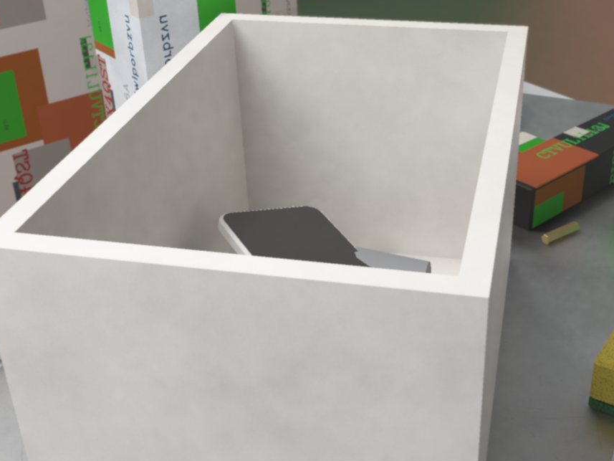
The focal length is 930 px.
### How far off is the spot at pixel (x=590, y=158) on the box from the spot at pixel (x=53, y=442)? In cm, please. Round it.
47

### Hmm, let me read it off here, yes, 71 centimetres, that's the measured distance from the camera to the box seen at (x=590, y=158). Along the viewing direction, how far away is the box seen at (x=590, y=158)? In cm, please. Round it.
71

